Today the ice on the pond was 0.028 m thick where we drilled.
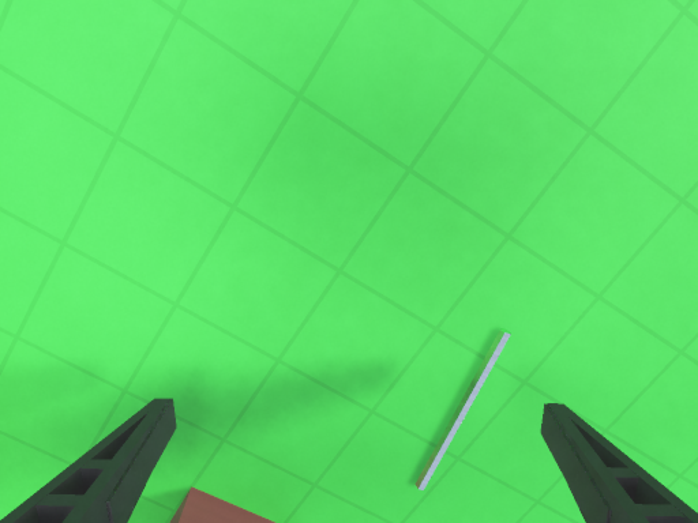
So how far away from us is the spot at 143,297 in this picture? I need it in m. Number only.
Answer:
0.13
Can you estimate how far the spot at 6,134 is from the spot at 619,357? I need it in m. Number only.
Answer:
0.165
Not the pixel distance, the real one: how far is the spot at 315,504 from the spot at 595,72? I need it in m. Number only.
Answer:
0.14
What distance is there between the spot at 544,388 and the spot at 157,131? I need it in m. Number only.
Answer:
0.122
